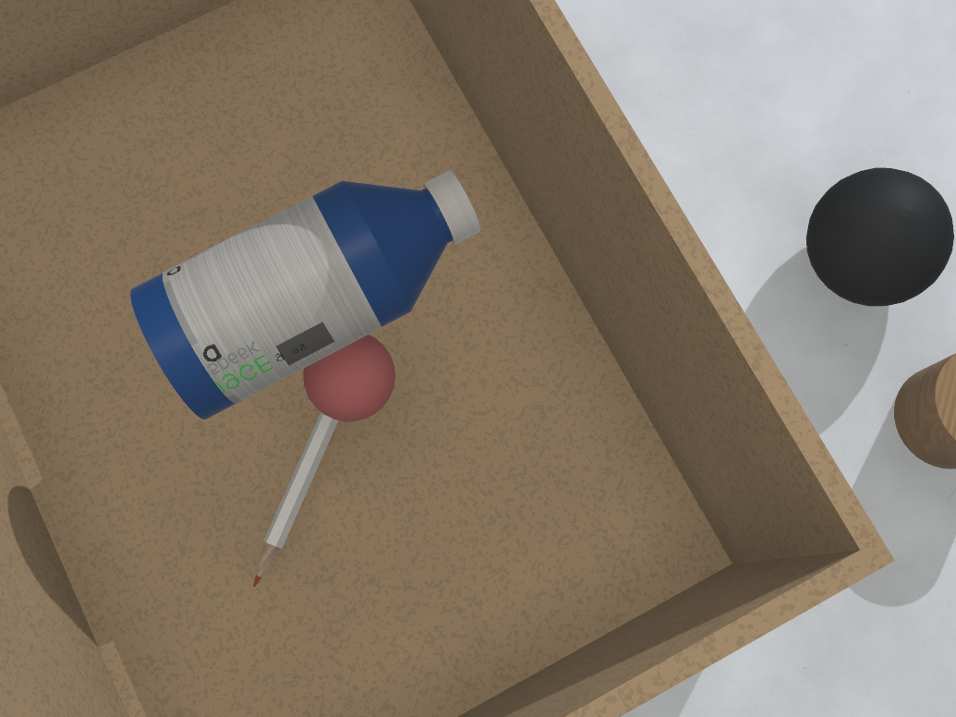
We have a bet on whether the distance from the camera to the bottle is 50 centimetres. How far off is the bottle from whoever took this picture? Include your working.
Physical span ~ 14.6 cm
Endpoints: (157, 360), (467, 198)
Span in the image = sqrt((467 - 157)**2 + (360 - 198)**2) = 350 px
Focal length ~ 1040 px
Distance = focal length * physical span / span in the image = 1040 * 14.6 / 350 = 43.4 cm
